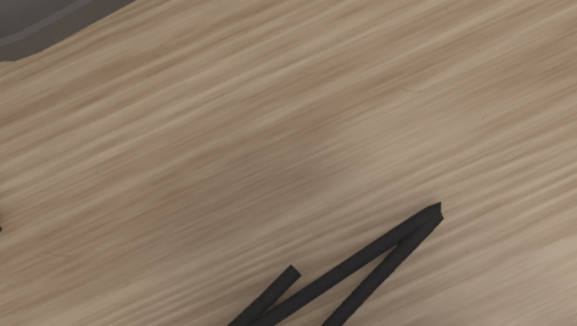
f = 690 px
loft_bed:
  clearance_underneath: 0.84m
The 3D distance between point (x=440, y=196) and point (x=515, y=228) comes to 0.032m.
